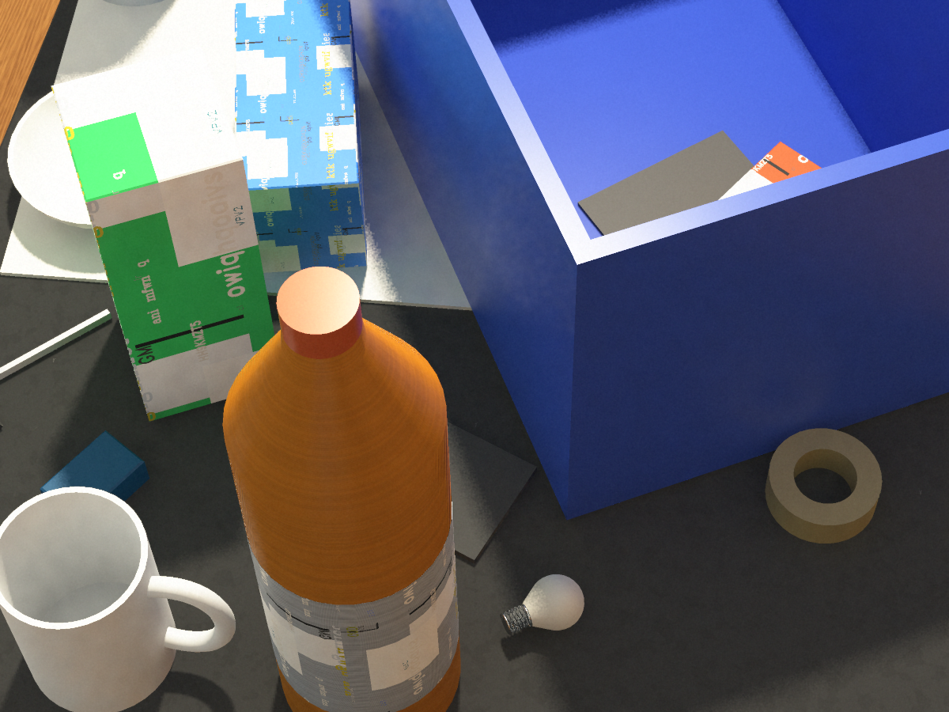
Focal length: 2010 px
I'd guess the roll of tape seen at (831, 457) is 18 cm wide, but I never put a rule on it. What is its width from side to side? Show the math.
Depth ≈ 101.4 cm
Edges: (769, 469), (876, 502)
Size in the image = √((876 − 769)² + (502 − 469)²) = 112 px
Actual size = depth × size in the image ÷ focal length = 101.4 × 112 ÷ 2010 = 5.7 cm
